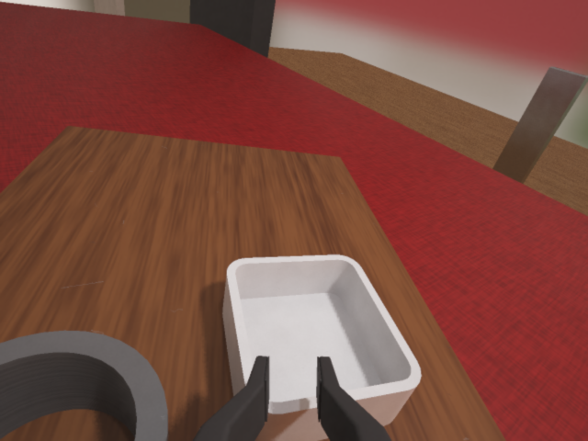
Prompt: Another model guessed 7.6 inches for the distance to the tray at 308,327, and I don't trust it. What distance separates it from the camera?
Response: around 9.6 inches

